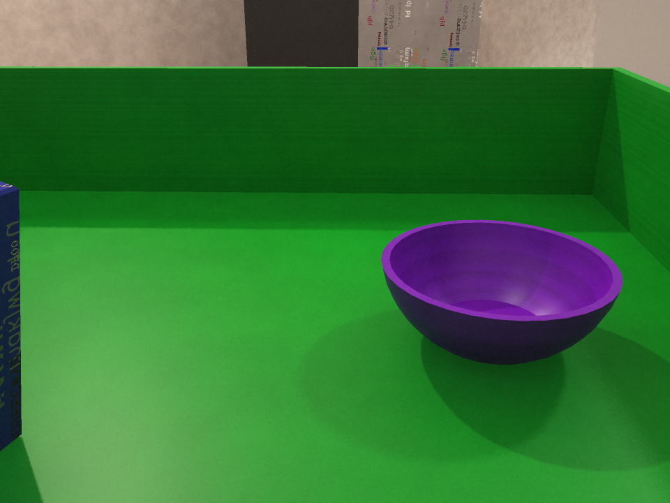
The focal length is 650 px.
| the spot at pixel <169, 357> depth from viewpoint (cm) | 22.7 |
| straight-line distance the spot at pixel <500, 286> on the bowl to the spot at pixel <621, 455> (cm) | 9 |
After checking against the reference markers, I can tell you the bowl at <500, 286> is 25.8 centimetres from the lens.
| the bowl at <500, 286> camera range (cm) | 25.8 |
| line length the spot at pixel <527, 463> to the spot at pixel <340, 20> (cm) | 278.1 |
